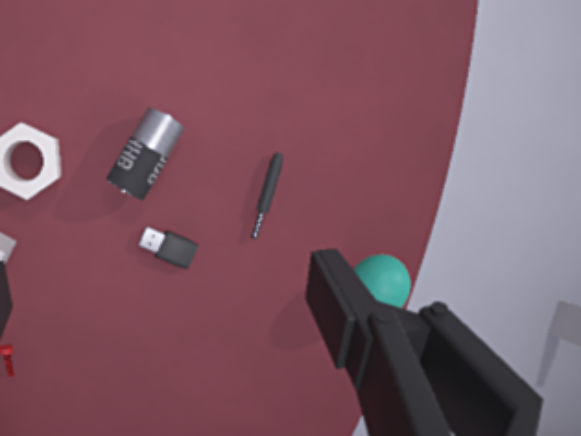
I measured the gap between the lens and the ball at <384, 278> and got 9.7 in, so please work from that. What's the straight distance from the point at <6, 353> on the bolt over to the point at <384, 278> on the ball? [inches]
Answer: 7.3 in
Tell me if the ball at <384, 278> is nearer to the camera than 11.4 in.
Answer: yes
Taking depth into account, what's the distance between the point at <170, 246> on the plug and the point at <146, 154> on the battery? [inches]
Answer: 1.9 in
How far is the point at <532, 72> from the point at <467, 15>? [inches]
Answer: 40.1 in
